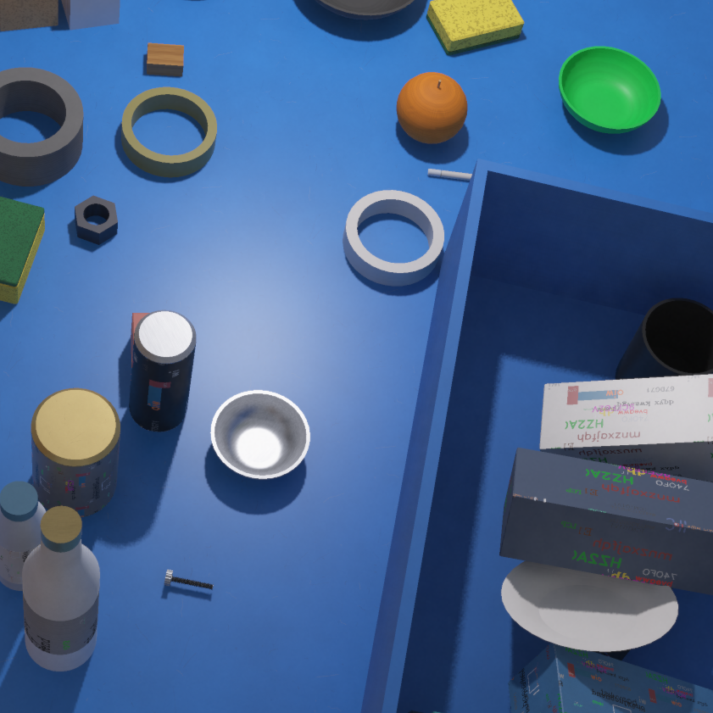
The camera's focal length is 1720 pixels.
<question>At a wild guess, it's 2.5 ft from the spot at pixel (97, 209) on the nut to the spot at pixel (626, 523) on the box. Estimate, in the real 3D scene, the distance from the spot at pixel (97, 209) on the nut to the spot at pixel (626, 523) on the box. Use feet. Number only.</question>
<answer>2</answer>
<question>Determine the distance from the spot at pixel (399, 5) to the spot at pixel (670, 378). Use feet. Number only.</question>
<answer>1.8</answer>
